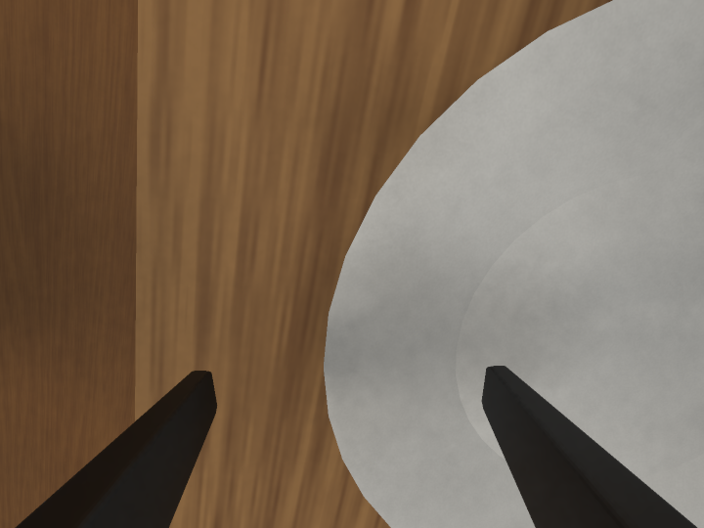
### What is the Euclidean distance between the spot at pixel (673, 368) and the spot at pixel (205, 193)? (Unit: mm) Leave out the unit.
175

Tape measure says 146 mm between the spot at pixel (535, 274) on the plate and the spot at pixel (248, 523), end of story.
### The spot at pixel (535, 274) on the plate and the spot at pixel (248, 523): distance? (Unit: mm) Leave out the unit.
146

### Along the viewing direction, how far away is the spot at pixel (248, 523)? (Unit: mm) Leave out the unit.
138

